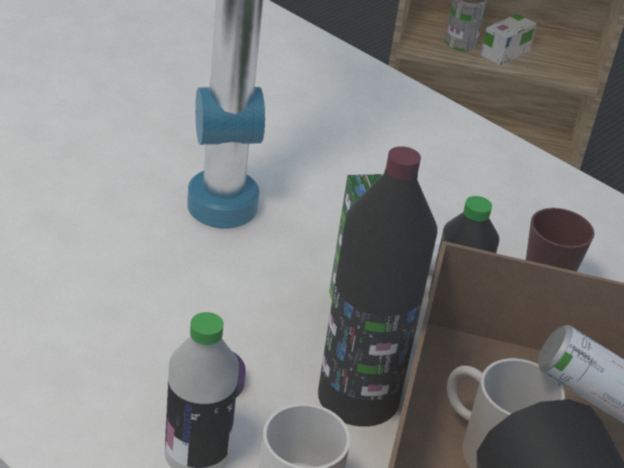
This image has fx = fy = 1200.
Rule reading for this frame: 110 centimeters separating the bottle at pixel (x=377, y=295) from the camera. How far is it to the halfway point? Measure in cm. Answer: 55 centimeters
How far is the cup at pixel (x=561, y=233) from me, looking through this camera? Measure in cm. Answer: 139 centimeters
